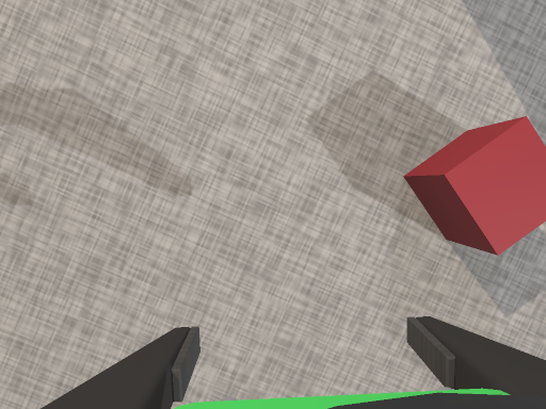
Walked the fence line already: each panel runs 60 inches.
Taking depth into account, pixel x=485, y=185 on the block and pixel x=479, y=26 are 3 inches apart.
